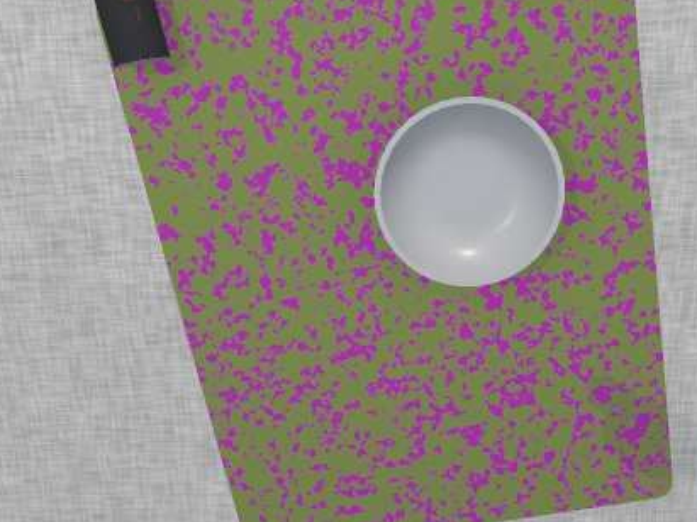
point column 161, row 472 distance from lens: 43.6 centimeters
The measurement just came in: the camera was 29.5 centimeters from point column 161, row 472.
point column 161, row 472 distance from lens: 29.5 centimeters
